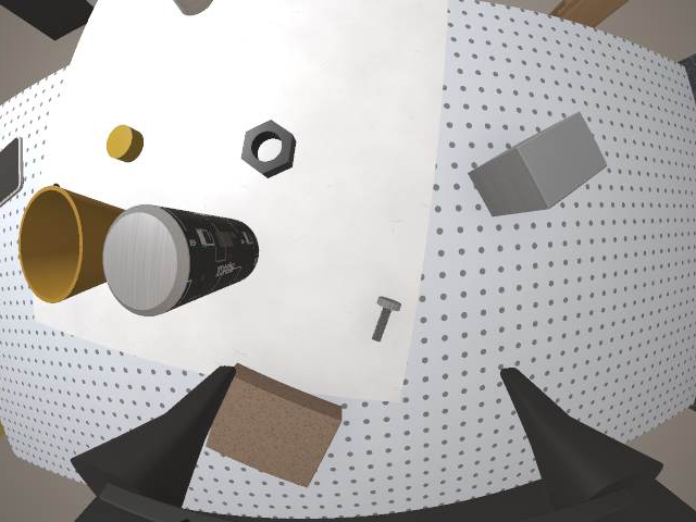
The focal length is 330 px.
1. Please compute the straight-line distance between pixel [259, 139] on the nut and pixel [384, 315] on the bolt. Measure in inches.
6.8 inches
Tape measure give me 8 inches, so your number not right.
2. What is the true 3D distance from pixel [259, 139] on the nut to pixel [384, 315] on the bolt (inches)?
8 inches
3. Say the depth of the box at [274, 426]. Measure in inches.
11.5 inches
